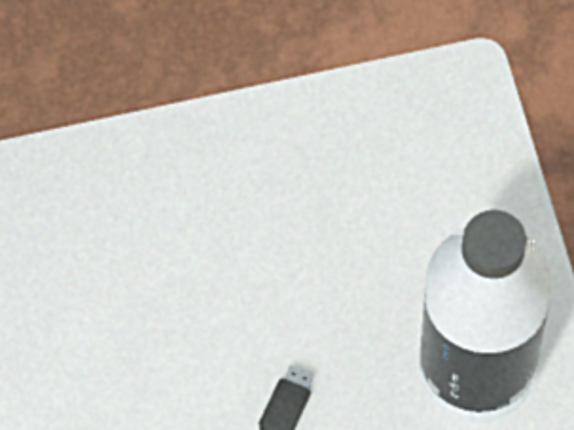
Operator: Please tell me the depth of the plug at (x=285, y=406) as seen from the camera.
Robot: 1.34 m
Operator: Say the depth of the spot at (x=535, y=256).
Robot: 1.24 m
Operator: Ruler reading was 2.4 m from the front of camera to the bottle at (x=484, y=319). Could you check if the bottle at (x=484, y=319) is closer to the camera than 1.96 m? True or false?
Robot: false
